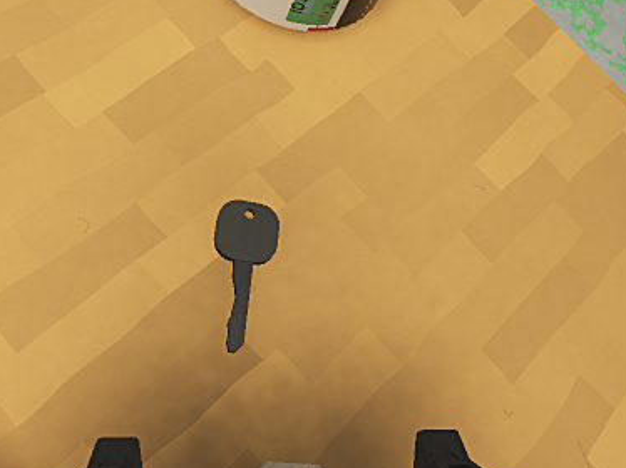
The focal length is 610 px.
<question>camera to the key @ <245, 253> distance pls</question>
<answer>218 mm.</answer>
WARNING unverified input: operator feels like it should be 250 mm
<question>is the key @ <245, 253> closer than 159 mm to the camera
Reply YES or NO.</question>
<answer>NO.</answer>
